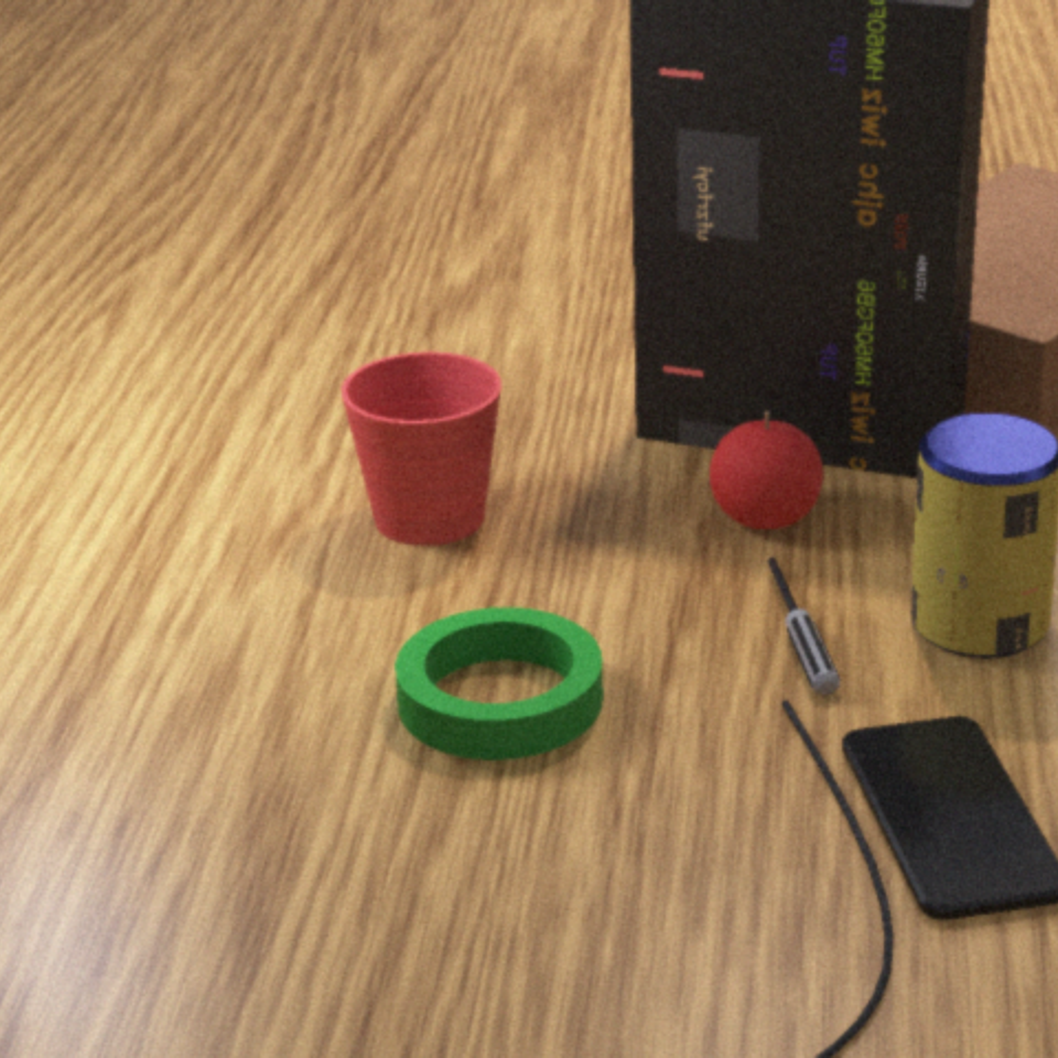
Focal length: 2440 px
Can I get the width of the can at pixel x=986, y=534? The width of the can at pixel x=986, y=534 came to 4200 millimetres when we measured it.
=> That 4200 millimetres doesn't fit this picture. I'd estimate 73 millimetres.
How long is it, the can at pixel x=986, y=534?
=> 126 millimetres
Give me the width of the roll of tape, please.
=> 102 millimetres
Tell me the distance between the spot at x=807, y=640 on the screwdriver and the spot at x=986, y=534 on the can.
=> 109 millimetres
